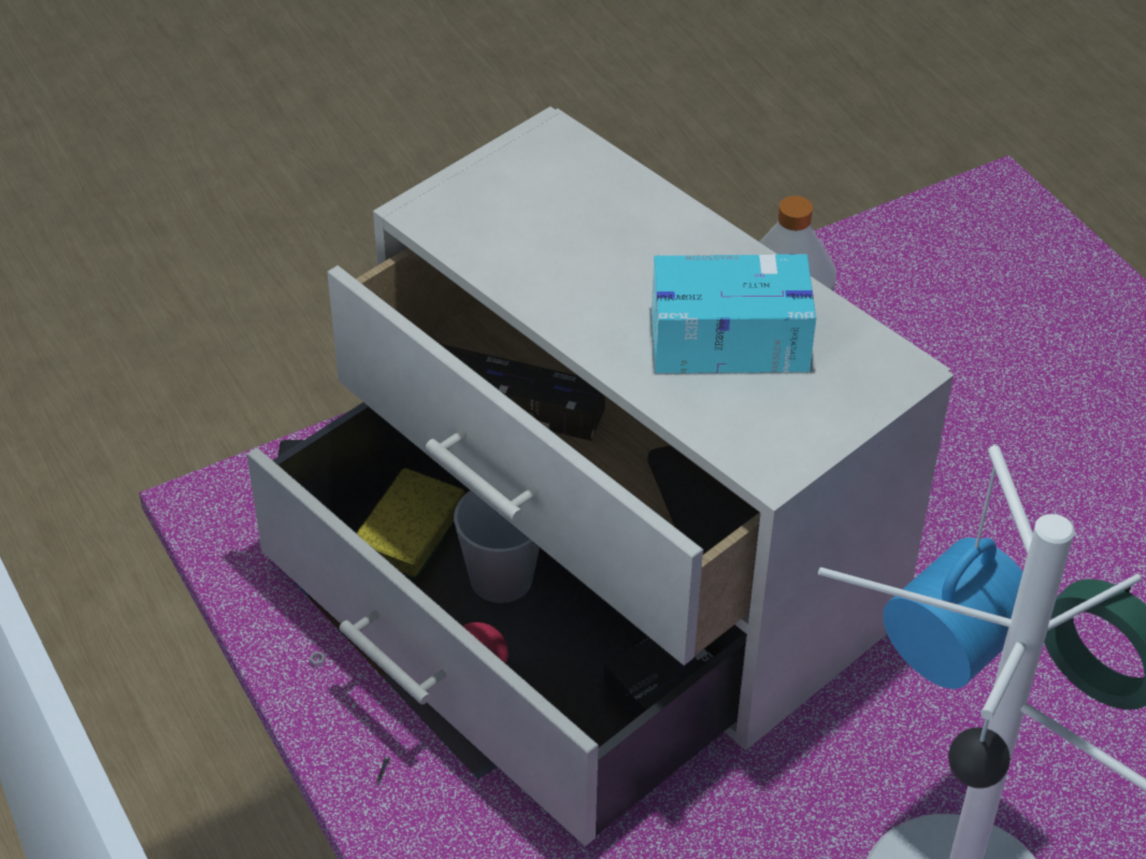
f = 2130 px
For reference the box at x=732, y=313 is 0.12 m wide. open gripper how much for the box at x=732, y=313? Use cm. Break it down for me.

True size ≈ 12.0 cm (as stated)
There's nothing to calculate: the width is 12.0 cm.
